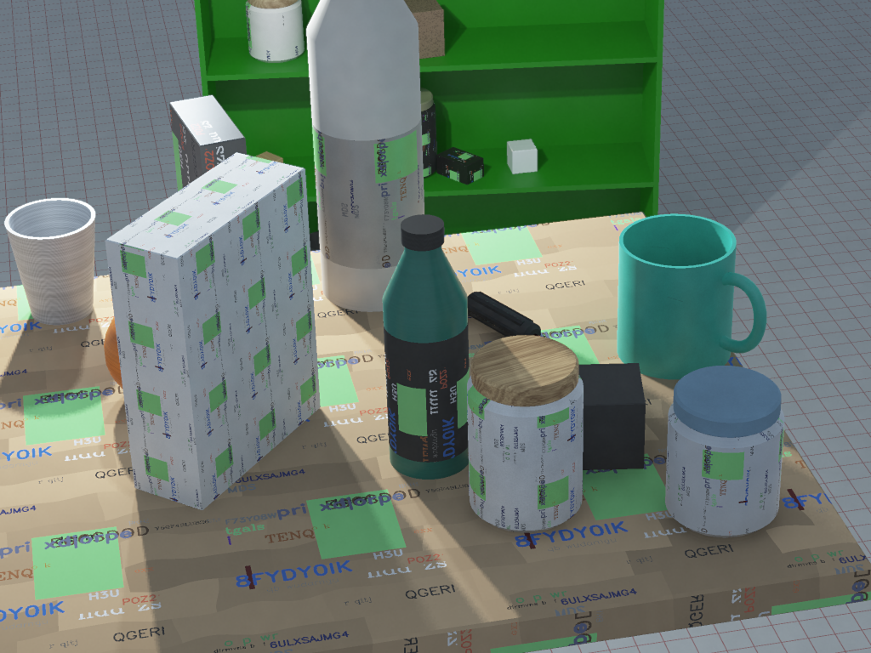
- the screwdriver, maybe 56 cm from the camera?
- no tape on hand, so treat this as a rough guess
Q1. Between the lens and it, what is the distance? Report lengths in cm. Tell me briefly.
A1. About 167 cm.

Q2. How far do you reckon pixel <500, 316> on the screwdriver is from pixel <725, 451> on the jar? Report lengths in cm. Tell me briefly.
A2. I'd say 33 cm.

